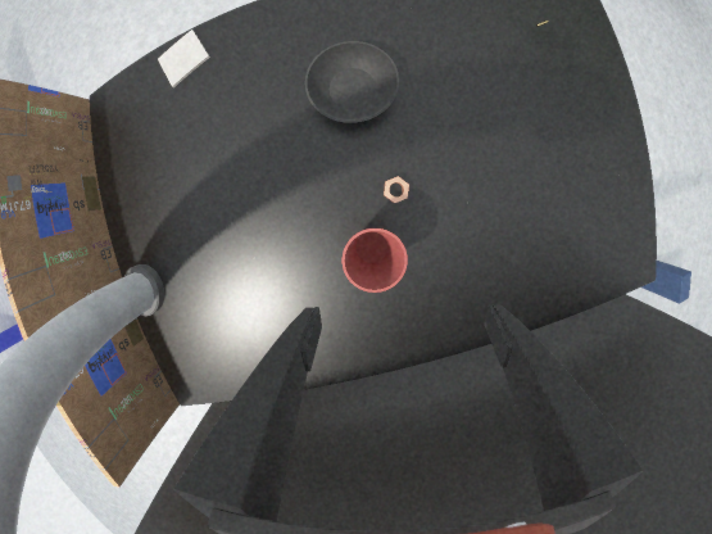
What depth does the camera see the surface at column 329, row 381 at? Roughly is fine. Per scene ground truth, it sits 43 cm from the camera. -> 43 cm
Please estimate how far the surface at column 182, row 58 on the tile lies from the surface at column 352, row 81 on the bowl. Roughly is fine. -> 26 cm
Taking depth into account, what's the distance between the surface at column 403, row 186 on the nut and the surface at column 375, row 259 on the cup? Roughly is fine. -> 10 cm
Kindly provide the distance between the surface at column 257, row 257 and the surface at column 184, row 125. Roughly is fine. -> 22 cm
